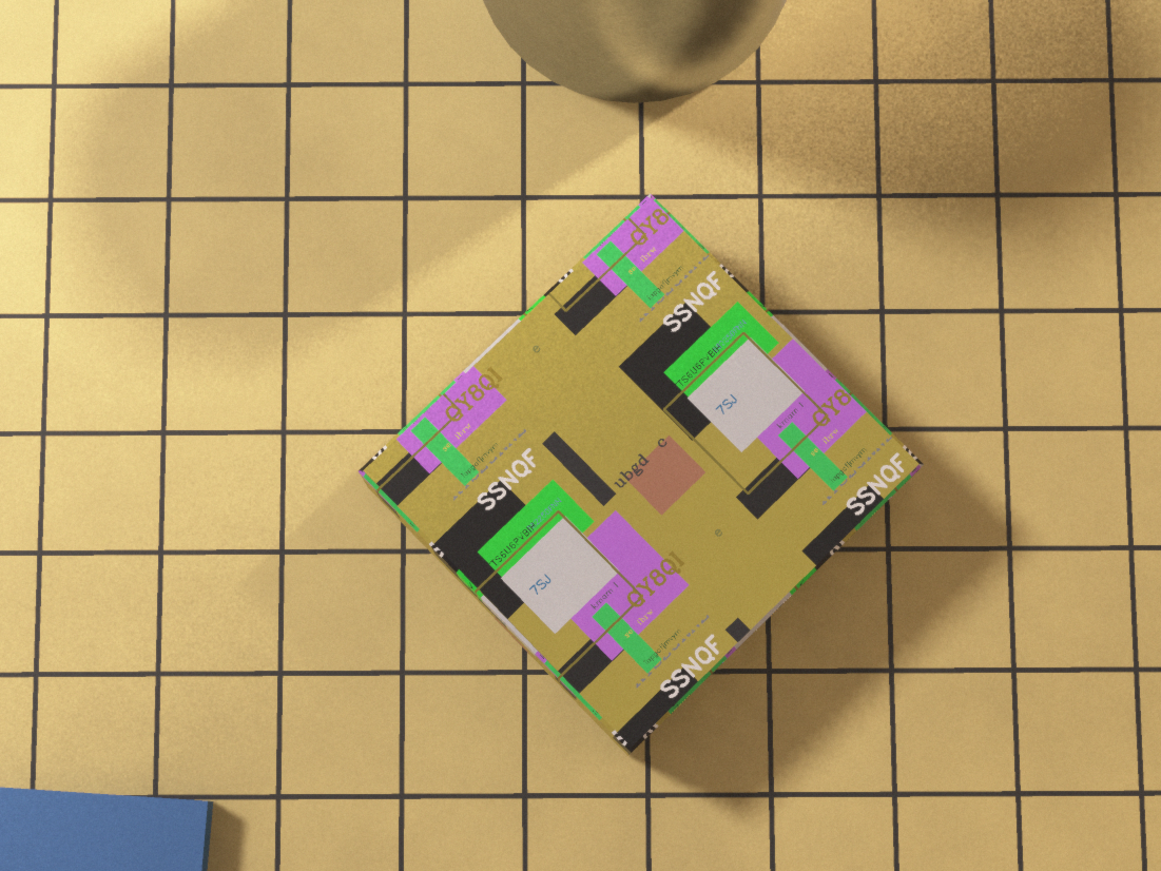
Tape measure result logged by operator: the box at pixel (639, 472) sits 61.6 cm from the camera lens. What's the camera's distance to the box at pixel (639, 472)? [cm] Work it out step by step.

Distance from the camera = 61.6 cm (from the question)
So the depth is 61.6 cm.
